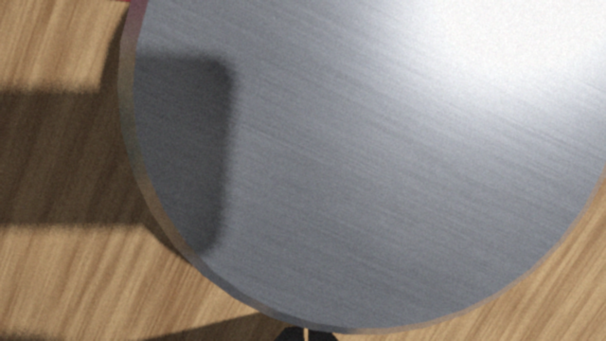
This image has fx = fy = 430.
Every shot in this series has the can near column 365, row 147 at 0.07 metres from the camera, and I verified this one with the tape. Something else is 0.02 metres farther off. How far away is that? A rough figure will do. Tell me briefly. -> That would be 0.09 metres.
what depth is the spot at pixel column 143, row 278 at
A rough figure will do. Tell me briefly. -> The spot at pixel column 143, row 278 sits 0.11 metres from the camera.
